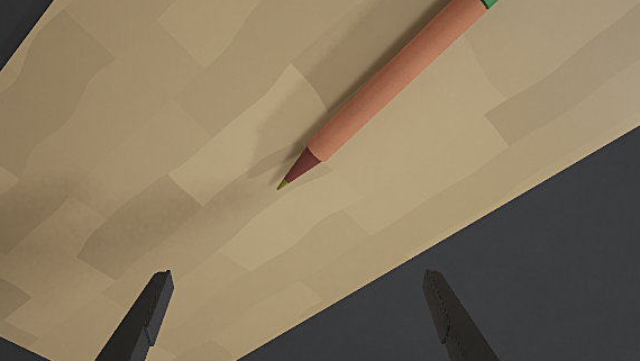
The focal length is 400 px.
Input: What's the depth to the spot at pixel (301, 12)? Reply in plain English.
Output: Estimated at 6.4 inches.
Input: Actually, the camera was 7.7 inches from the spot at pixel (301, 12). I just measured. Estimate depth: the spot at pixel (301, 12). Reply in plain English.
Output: 7.7 inches.
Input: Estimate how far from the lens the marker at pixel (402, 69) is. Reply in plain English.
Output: 7.8 inches from the camera.
